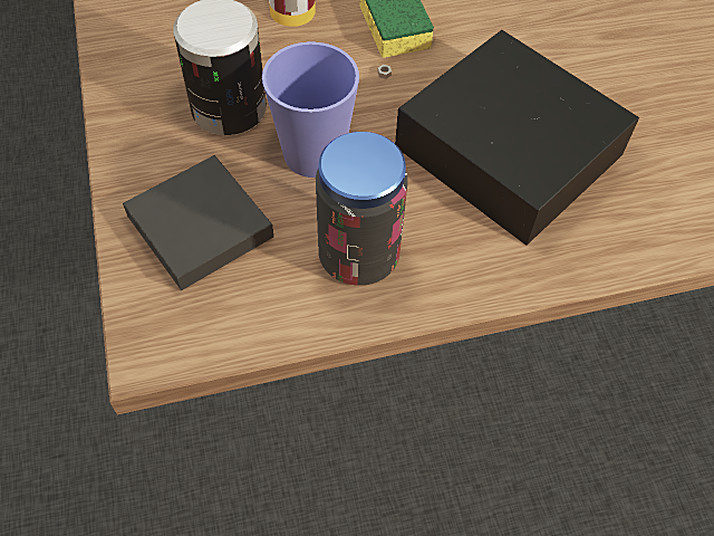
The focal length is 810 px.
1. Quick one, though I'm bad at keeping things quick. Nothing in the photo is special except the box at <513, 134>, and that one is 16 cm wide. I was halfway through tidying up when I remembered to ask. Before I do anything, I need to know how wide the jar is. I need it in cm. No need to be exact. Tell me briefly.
6 cm wide.
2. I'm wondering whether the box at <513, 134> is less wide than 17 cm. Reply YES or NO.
YES
